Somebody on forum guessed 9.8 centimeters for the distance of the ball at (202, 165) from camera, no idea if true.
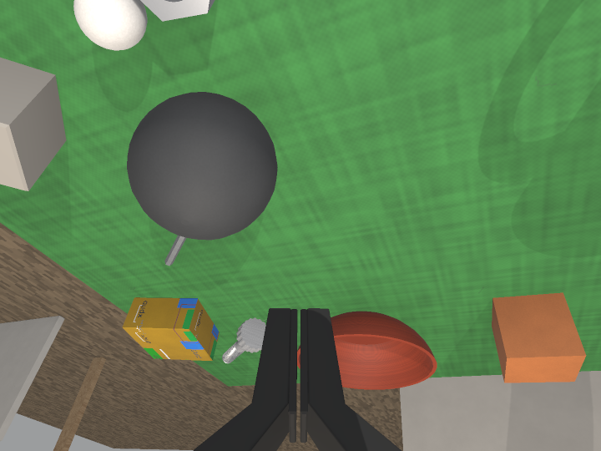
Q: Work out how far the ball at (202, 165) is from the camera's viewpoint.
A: Approx. 15.6 centimeters
